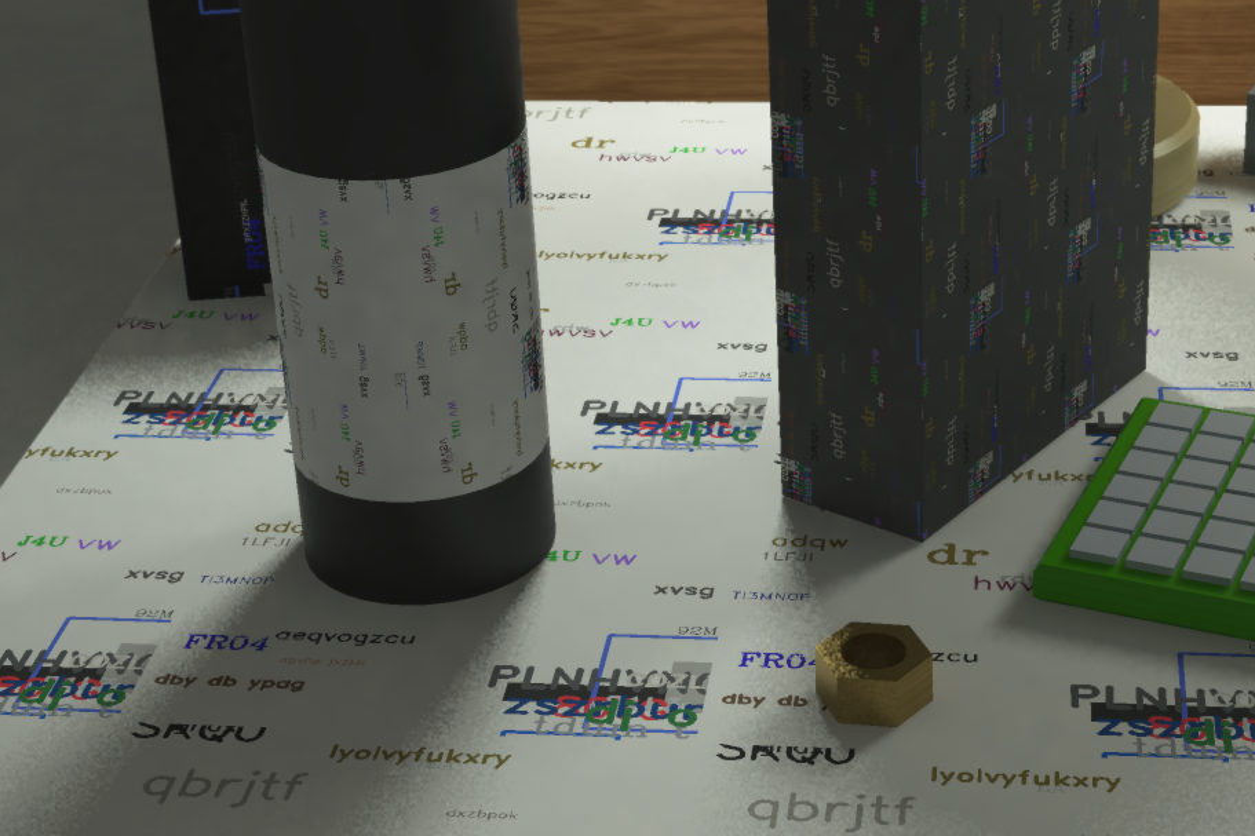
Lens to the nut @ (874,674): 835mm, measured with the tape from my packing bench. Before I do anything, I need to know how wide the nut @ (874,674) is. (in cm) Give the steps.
Distance from the camera = 83.5 cm (given)
Opposite edges: (816, 674), (931, 674)
Size in pixels = 931 - 816 = 115 px
Focal length ≈ 2670 px
Real size = distance from the camera · size in pixels / focal length = 83.5 · 115 / 2670 = 3.6 cm
